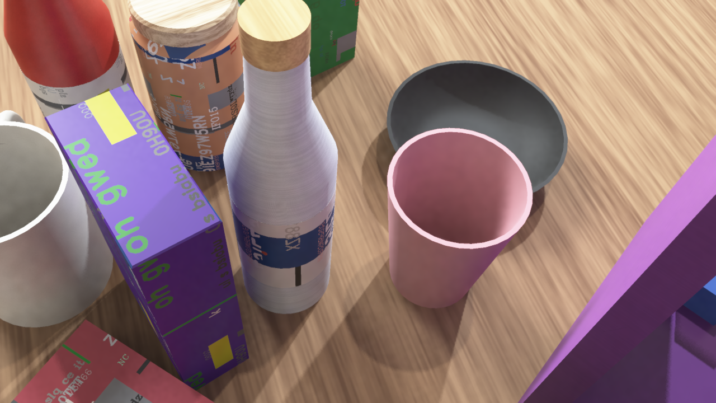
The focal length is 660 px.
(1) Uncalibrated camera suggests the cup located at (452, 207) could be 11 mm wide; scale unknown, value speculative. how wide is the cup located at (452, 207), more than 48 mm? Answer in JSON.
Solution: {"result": true}
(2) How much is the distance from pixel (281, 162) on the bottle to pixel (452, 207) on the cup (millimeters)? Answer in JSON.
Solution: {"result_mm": 175}
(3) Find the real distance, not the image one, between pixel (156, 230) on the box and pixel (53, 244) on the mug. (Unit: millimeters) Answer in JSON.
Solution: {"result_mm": 127}
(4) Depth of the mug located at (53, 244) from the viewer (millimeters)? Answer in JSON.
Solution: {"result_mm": 375}
